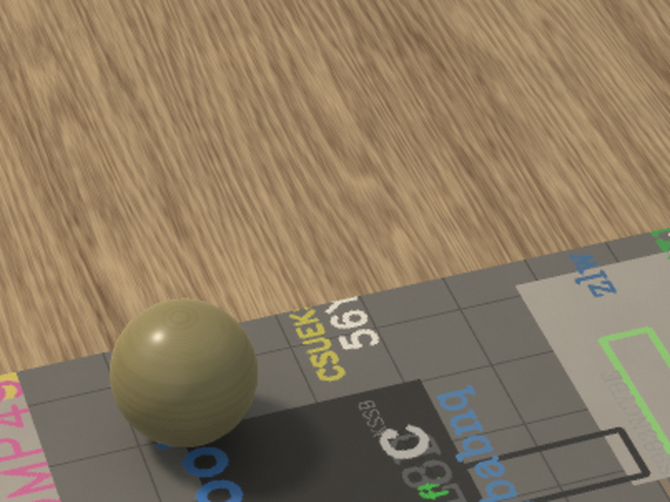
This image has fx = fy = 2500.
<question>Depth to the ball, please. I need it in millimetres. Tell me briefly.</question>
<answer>It's roughly 699 mm from the lens.</answer>
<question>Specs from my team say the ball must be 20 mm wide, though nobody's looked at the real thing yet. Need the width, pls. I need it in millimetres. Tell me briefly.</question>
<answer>Around 42 mm, I'd say.</answer>
